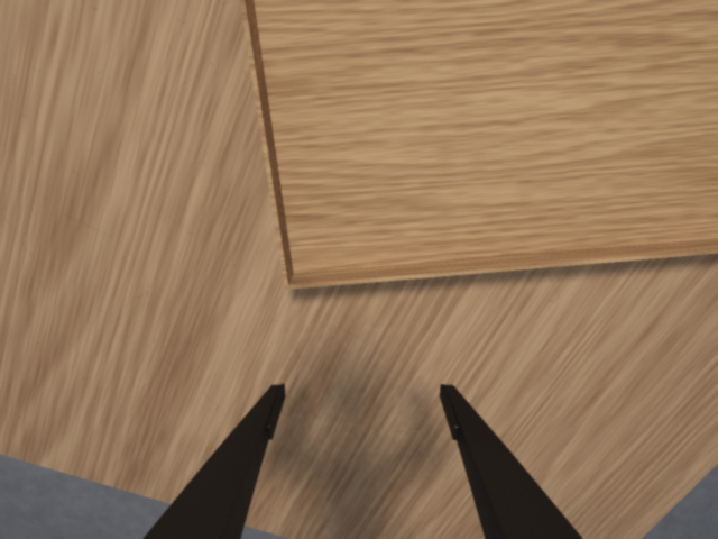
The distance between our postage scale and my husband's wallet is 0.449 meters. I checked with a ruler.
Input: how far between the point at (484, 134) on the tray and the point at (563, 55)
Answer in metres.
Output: 0.05
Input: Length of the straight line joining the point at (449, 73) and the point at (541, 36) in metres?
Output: 0.046
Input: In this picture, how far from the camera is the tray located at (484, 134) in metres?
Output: 0.18
